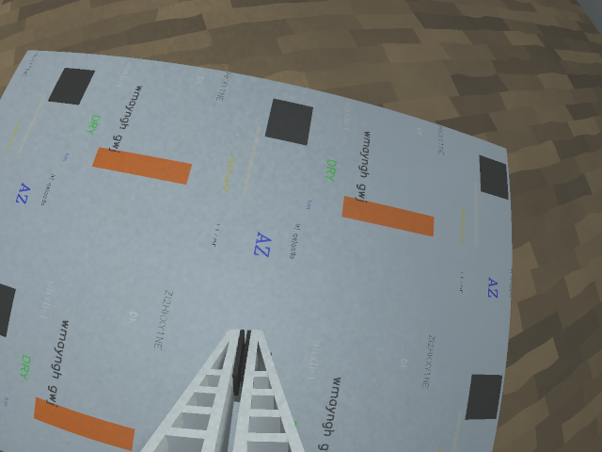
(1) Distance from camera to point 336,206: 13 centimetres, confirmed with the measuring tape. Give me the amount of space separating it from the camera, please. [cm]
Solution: 13 centimetres
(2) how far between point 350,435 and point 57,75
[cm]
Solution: about 18 centimetres
